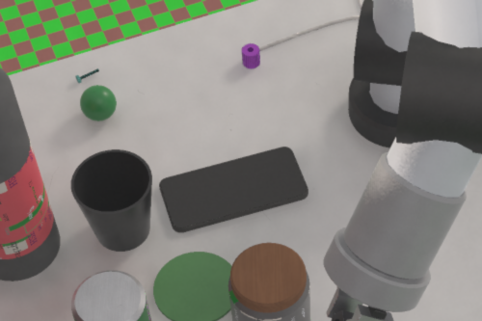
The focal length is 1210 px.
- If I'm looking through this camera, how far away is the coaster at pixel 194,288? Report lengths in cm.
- 121 cm
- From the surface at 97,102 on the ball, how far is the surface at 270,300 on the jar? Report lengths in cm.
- 35.8 cm
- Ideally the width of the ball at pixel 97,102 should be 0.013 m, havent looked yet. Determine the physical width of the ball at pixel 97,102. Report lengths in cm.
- 3.8 cm
